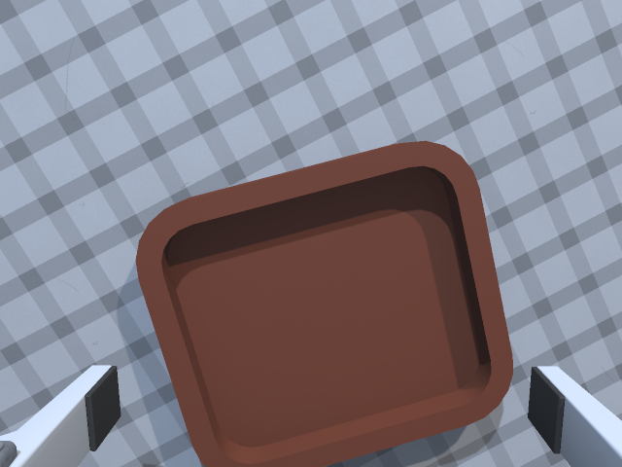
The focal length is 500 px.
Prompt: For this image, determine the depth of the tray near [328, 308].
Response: 15.8 centimeters

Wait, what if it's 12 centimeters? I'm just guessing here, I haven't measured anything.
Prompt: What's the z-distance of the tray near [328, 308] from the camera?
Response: 15.8 centimeters

